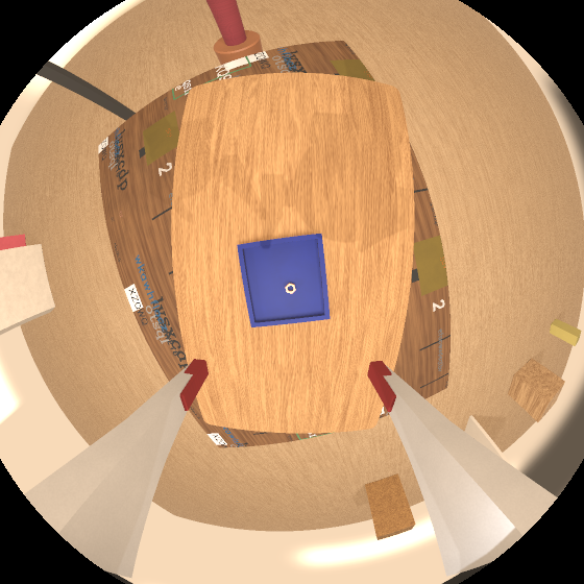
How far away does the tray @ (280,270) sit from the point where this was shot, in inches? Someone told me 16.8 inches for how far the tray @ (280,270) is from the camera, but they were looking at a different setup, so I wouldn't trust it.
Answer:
11.3 inches
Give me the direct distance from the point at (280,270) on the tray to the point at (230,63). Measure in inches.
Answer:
16 inches
